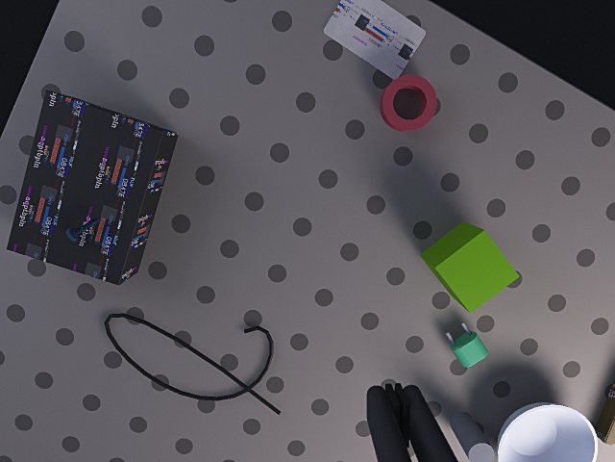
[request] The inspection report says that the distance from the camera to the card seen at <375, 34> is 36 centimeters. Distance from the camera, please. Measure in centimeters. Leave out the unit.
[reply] 36
